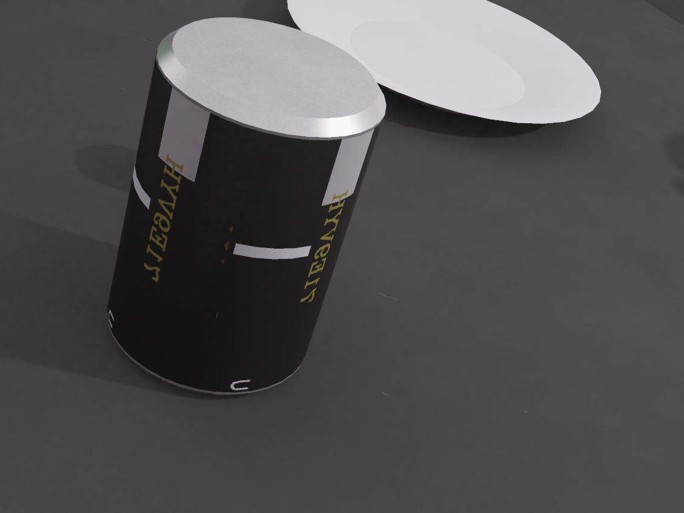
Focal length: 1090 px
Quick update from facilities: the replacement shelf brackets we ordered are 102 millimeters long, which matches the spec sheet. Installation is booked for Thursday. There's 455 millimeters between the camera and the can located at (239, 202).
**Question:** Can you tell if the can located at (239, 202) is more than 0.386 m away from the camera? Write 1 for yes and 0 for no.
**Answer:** 1

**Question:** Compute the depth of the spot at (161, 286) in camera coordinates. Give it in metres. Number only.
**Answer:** 0.488

